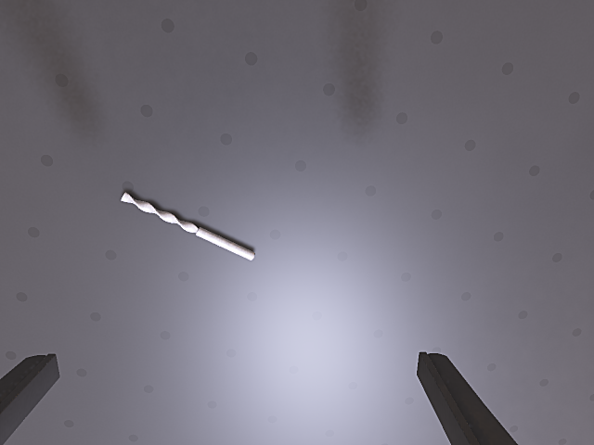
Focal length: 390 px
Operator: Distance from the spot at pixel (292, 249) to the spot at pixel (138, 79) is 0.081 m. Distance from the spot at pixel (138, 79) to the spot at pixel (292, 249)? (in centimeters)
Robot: 8.1 cm
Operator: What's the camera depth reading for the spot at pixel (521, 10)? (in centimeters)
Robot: 13.1 cm
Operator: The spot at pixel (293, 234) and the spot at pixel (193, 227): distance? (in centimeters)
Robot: 3.8 cm
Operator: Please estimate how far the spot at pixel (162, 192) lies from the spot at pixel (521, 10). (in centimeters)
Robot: 13.9 cm
